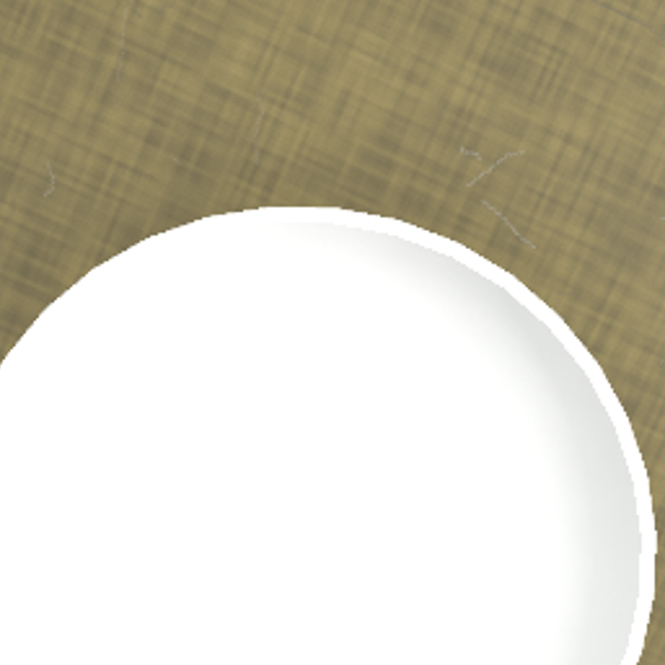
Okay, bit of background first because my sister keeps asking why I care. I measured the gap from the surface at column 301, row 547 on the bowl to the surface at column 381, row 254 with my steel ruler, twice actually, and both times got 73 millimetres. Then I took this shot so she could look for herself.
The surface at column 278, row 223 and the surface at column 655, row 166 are 87 millimetres apart.
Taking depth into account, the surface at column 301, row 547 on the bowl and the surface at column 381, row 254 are 73 millimetres apart.
